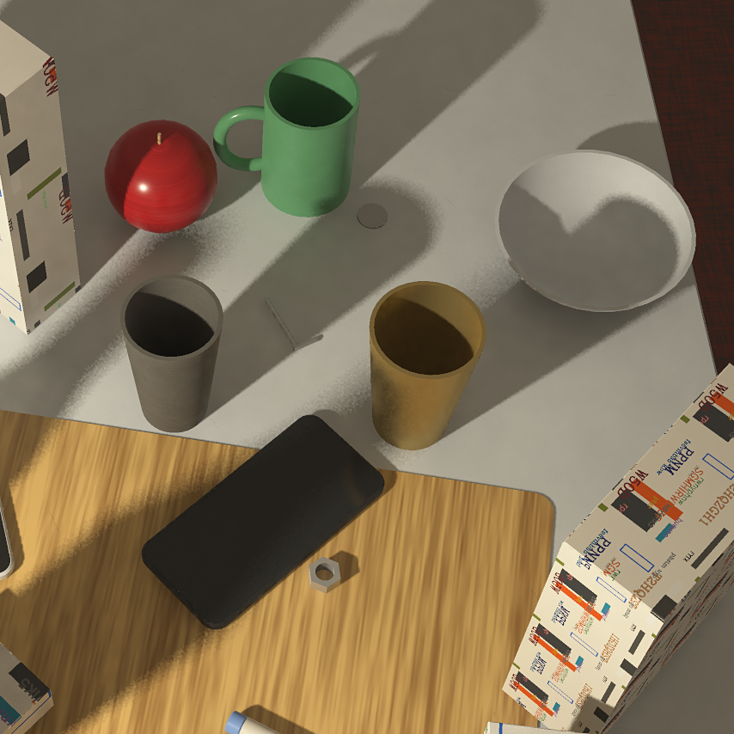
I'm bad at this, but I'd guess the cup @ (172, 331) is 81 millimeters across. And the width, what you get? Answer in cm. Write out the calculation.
Distance ~ 107.5 cm
Opposite edges: (126, 345), (214, 360)
Apparent span = sqrt((214 - 126)**2 + (360 - 345)**2) = 89 px
Focal length ~ 1680 px
Physical span = distance * apparent span / focal length = 107.5 * 89 / 1680 = 5.7 cm
